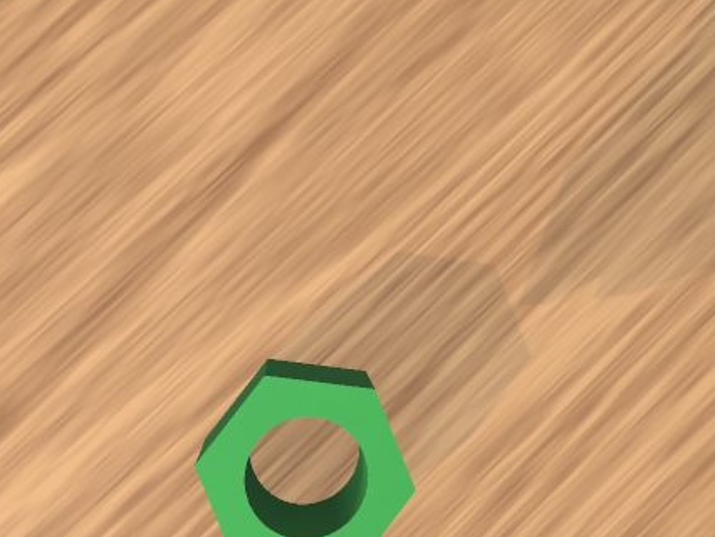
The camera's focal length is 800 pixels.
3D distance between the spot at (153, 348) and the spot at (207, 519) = 0.03 m
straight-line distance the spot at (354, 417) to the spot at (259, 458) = 0.03 m
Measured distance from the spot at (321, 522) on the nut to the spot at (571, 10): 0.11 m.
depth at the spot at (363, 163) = 0.16 m
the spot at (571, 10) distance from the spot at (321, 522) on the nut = 0.11 m
